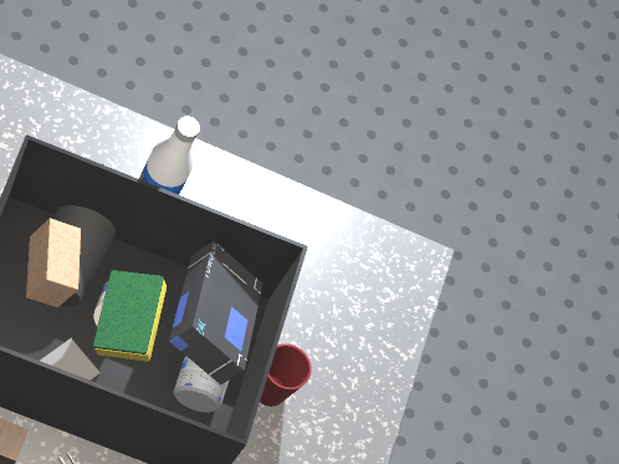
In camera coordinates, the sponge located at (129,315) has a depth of 8.2 ft.
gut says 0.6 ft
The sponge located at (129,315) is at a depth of 8.2 ft.
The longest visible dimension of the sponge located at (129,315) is 0.4 ft.
